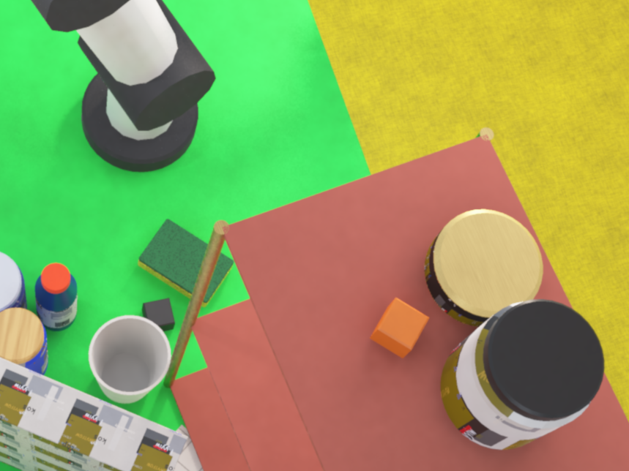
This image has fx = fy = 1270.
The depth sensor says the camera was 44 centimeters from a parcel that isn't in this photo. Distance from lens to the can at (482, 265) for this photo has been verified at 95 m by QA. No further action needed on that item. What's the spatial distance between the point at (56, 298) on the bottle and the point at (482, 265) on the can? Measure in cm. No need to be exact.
57 centimeters
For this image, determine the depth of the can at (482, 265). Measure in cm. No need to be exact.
That 95 m doesn't fit this picture. I'd estimate 95 centimeters.
